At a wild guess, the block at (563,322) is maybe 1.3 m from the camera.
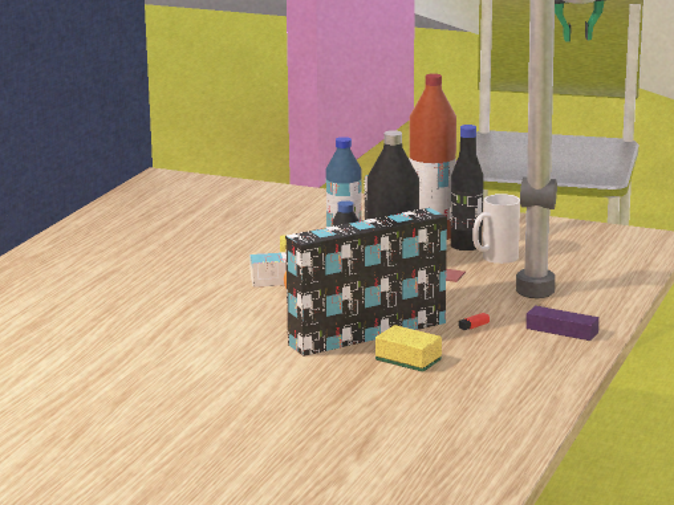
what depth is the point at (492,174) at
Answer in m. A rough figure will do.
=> It's 4.3 m away.
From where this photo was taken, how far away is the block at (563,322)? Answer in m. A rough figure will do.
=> Roughly 2.9 m.
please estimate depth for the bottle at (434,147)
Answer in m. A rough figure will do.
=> About 3.2 m from the camera.
